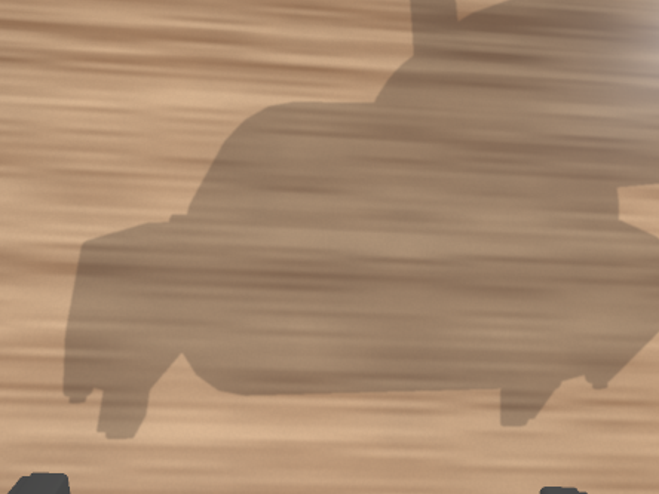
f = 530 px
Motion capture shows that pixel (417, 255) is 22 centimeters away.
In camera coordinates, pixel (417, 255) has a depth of 22 centimeters.
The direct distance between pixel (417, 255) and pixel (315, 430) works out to 8 centimeters.
